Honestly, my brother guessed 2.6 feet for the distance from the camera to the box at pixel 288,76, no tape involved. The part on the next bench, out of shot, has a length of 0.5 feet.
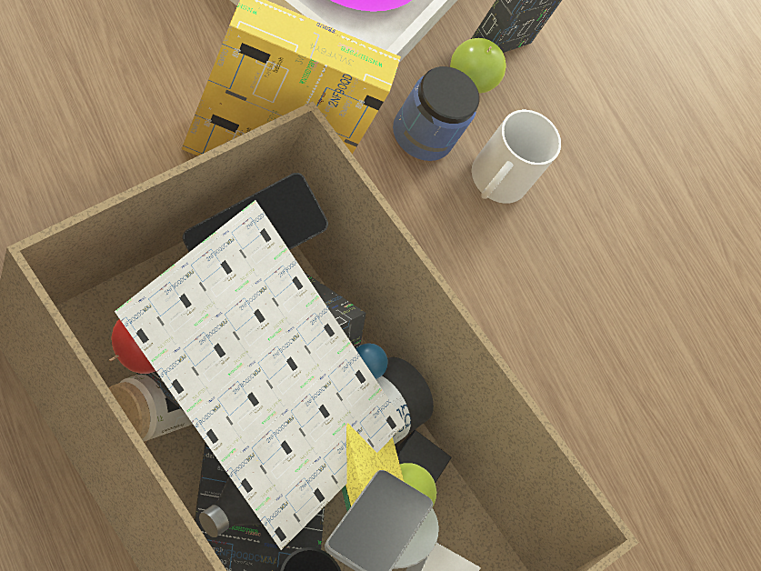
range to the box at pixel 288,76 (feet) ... 5.3
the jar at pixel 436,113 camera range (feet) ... 5.9
